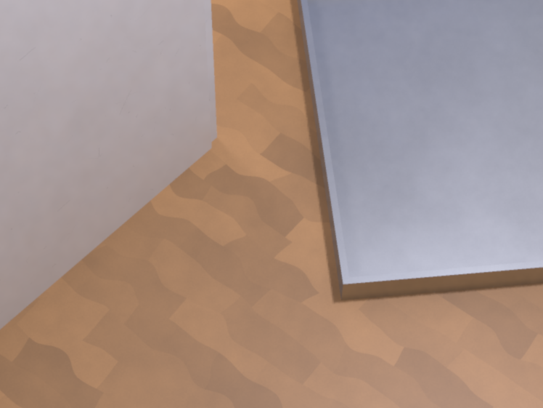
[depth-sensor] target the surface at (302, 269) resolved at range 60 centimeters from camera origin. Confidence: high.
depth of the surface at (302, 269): 60 centimeters
